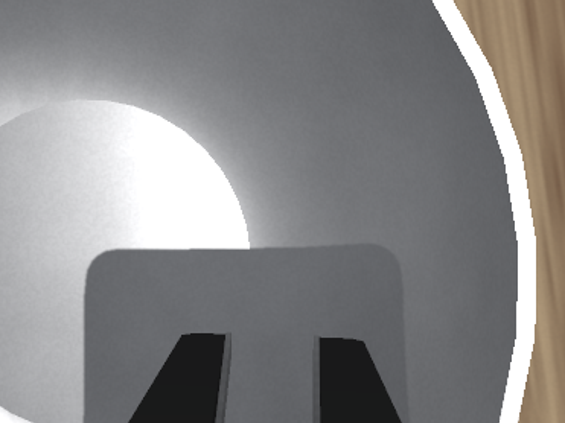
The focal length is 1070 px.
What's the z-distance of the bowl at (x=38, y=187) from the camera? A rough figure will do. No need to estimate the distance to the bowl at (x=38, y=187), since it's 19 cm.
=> 19 cm
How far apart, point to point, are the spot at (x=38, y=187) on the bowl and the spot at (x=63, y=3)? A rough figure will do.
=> 3 cm
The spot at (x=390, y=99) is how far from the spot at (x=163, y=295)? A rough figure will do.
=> 5 cm
